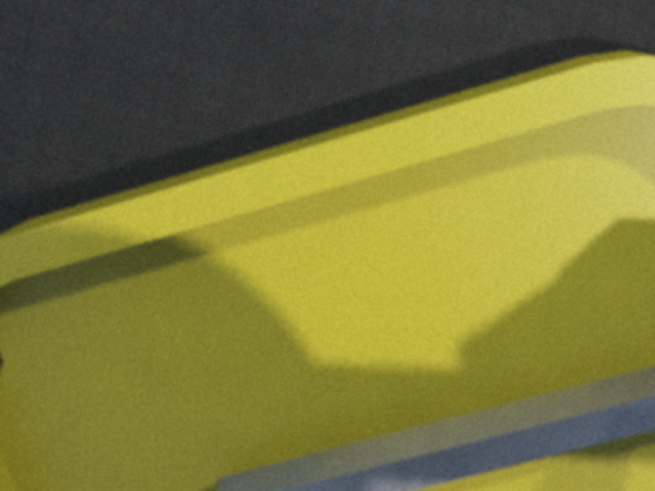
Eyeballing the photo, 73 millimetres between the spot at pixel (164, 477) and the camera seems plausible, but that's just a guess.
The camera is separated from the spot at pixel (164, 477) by 138 millimetres.
